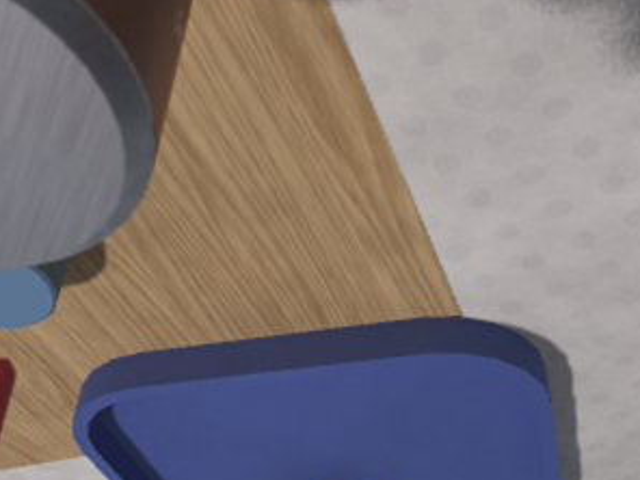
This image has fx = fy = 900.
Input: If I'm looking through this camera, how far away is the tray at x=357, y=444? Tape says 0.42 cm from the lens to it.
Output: That 0.42 cm doesn't fit this picture. I'd estimate 0.421 meters.
